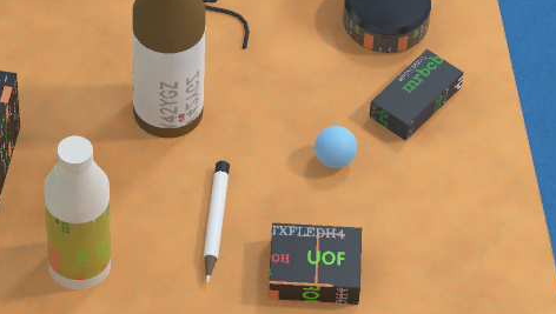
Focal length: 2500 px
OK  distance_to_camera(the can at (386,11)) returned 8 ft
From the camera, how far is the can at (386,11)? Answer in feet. 8 ft
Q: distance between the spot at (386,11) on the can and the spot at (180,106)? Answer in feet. 0.8 ft
